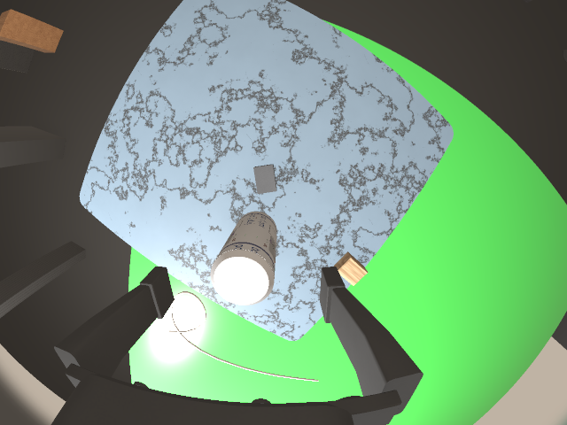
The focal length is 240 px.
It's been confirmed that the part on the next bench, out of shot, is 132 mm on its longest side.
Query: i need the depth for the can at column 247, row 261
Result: 184 mm
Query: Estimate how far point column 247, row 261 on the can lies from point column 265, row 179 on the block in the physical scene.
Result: 128 mm
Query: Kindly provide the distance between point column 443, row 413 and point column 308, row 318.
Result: 696 mm
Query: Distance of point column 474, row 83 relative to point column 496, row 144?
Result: 1315 mm
